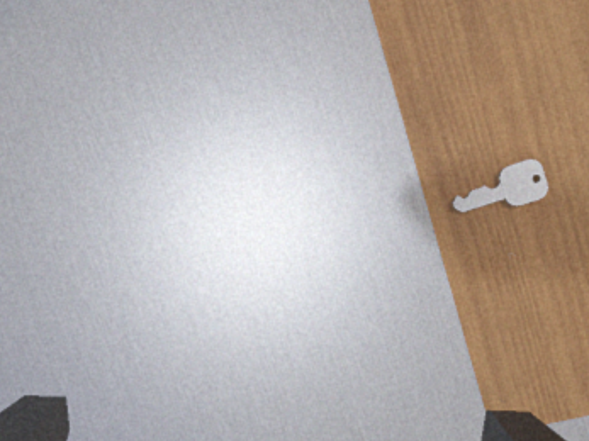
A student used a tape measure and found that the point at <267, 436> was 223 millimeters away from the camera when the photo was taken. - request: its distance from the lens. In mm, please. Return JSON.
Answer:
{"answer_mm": 223}
